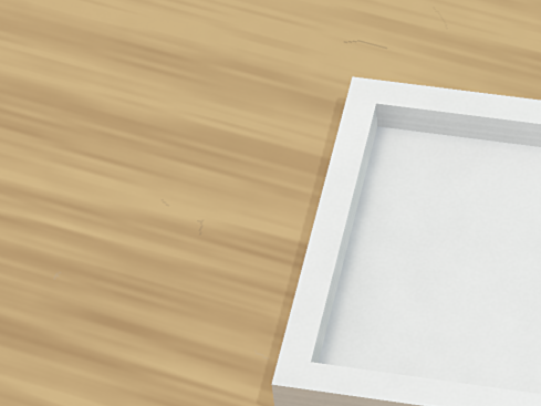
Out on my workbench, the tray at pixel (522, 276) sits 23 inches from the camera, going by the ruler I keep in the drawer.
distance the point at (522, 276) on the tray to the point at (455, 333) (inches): 0.9
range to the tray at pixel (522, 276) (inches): 23
